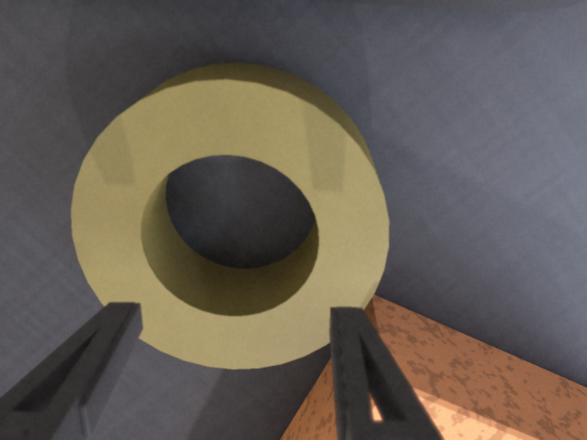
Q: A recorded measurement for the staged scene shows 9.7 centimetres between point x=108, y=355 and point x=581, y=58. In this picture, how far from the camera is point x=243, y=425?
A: 14.3 centimetres.
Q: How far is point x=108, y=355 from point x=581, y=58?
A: 9.7 centimetres.
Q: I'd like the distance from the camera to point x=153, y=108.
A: 9.2 centimetres.
